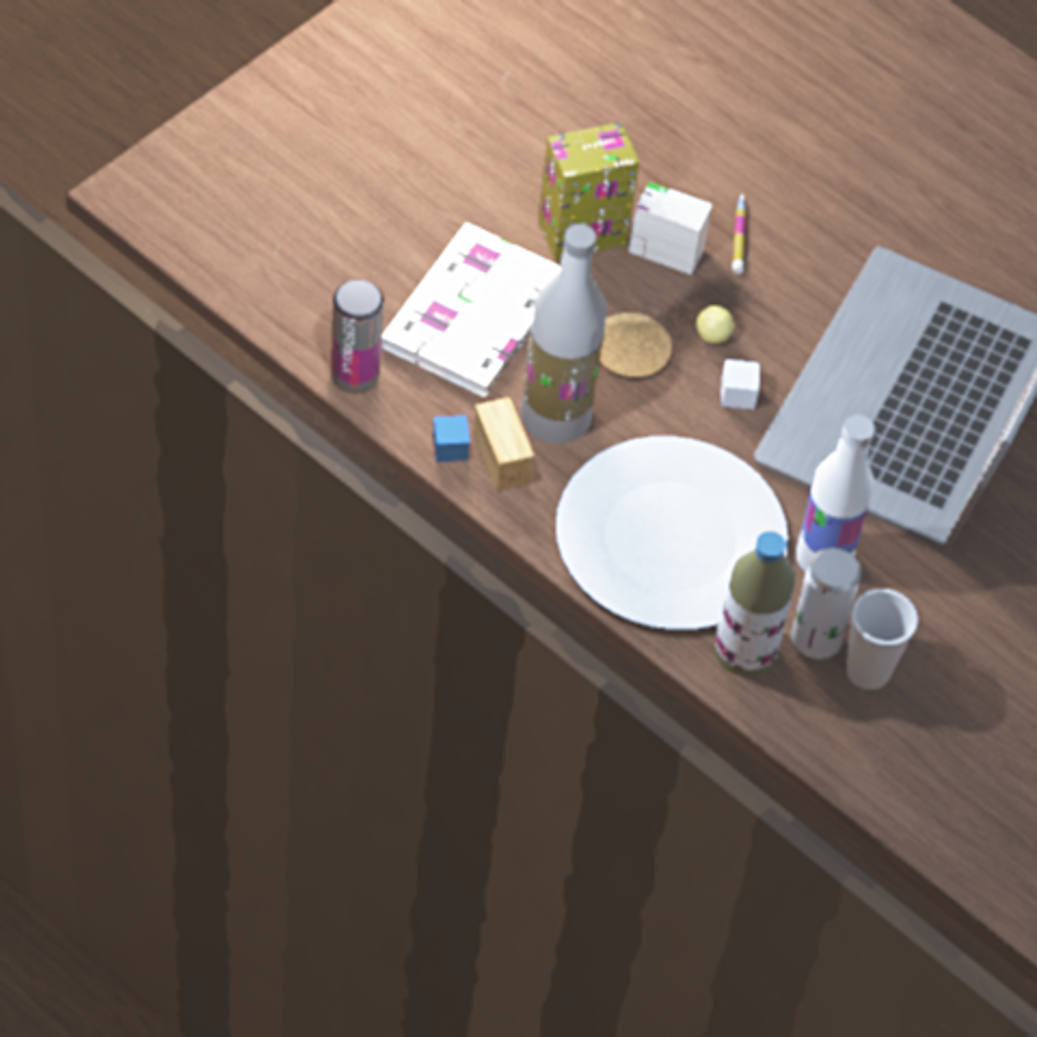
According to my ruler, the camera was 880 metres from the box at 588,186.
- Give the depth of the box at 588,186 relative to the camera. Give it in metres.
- 880 metres can't be right. It looks like about 3.51 metres.
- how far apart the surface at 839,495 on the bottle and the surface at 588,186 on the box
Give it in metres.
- 0.49 metres
